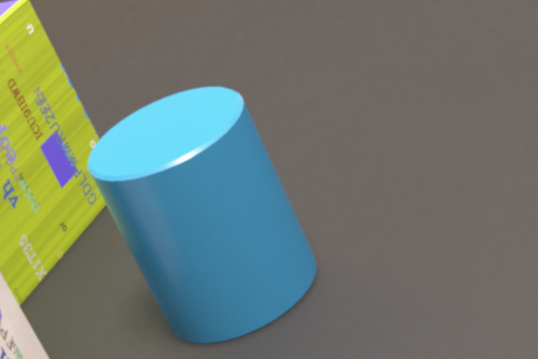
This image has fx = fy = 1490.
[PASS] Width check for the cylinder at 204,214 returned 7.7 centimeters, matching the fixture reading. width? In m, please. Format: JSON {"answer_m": 0.077}
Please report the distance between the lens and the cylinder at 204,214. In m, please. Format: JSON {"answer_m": 0.679}
